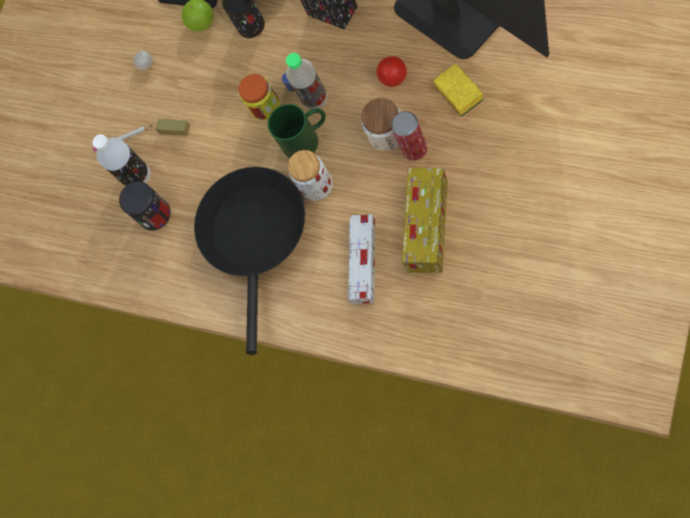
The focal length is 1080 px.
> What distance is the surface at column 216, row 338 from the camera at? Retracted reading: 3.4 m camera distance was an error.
Approximately 3.1 m.
